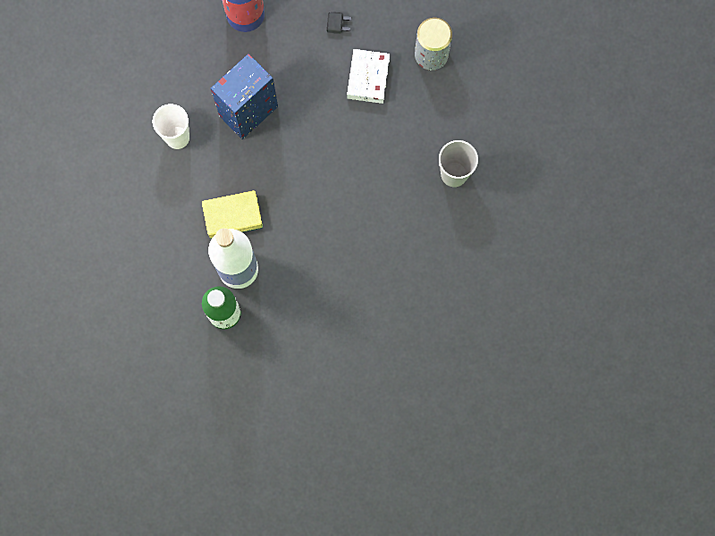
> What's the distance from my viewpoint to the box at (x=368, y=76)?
Approximately 2.78 metres
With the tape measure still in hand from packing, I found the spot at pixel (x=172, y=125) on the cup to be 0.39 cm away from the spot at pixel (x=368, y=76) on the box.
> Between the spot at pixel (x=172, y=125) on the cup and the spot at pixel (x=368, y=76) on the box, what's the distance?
That 0.39 cm doesn't fit this picture. I'd estimate 0.39 metres.
